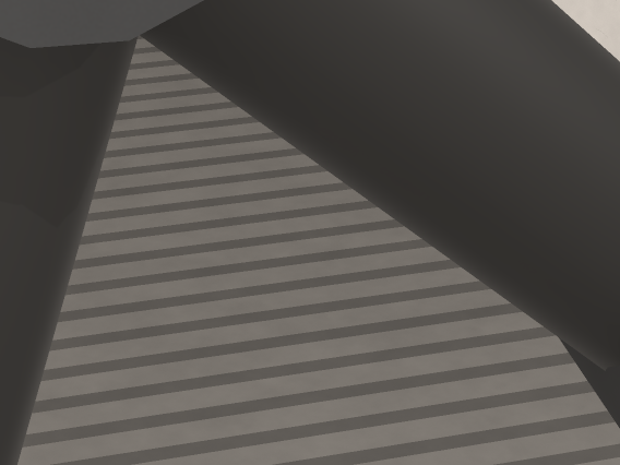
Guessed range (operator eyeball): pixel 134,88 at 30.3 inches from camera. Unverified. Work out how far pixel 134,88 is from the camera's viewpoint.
100.9 inches or so.
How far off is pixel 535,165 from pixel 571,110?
That's roughly 0.5 inches.
